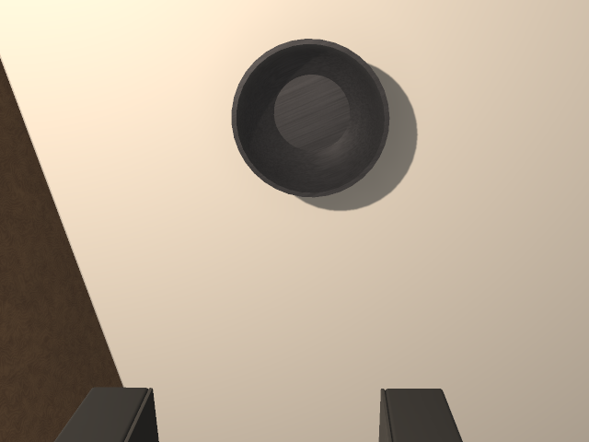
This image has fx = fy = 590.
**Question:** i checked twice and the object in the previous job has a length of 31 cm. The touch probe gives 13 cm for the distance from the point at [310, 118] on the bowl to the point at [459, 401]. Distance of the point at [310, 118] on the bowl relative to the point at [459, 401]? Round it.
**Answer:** 13 cm

